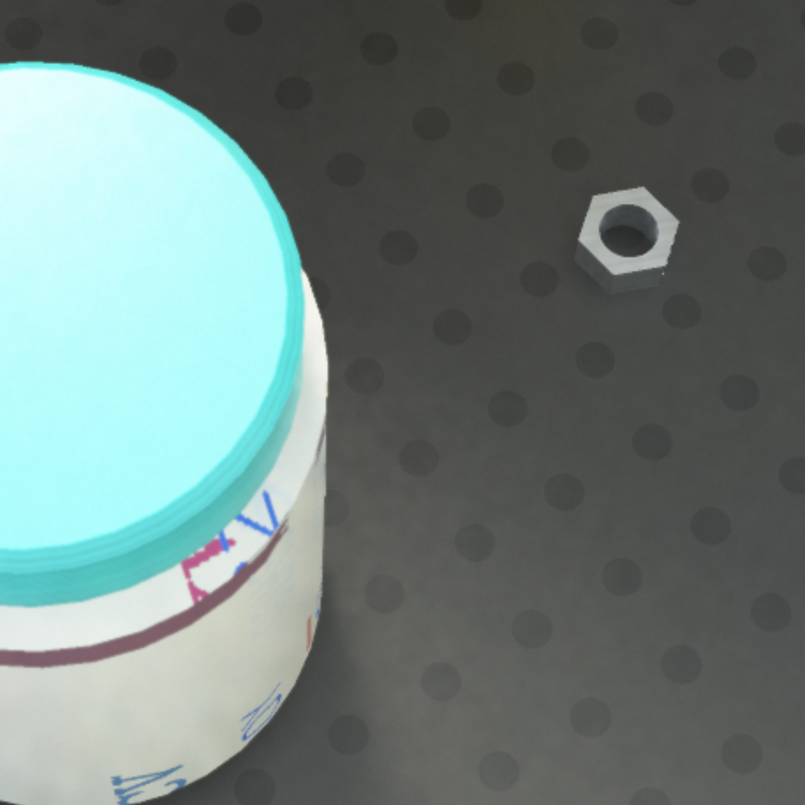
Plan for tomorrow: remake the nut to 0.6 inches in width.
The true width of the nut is 0.5 inches.
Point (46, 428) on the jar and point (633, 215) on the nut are 5.4 inches apart.
